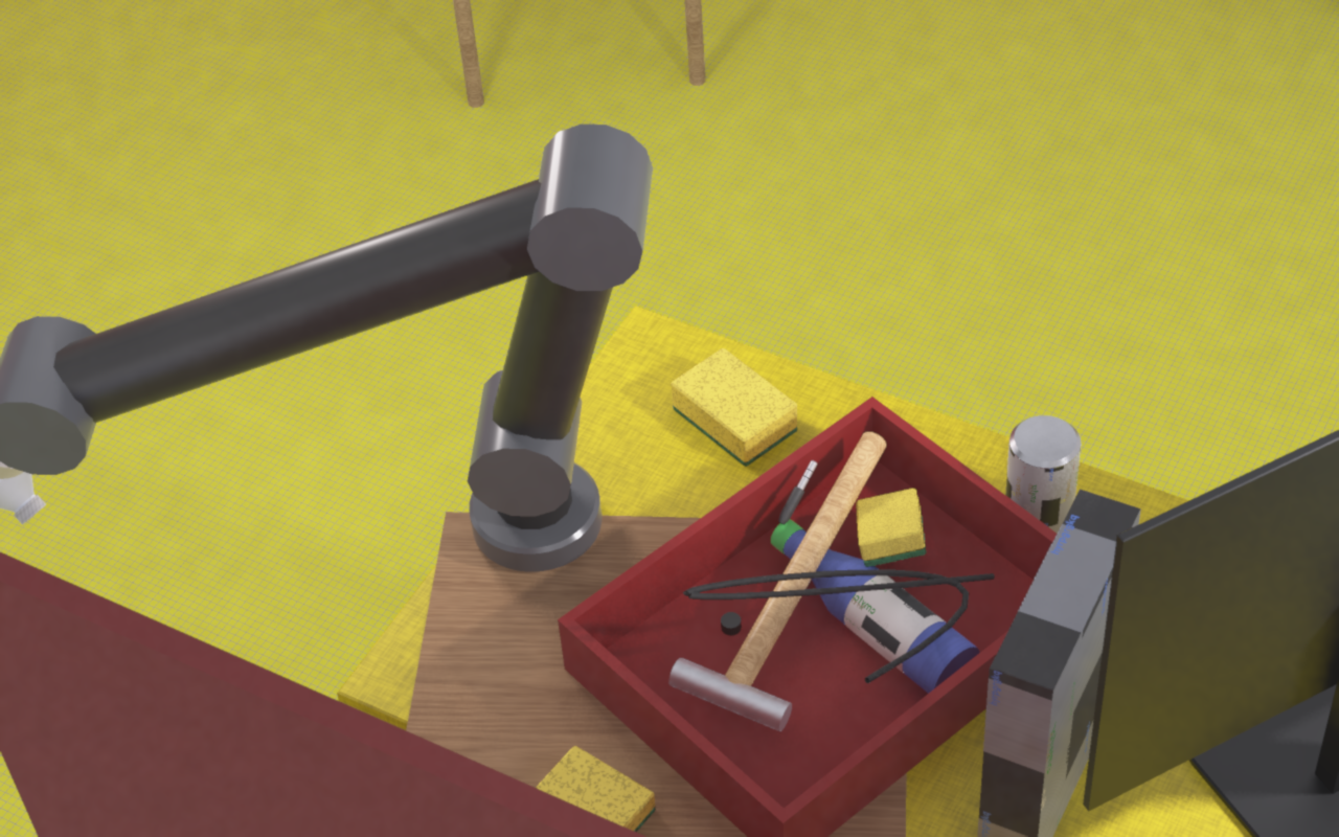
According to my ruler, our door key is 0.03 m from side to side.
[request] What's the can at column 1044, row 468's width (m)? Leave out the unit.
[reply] 0.06
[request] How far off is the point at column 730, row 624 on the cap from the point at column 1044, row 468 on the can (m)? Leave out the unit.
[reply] 0.33
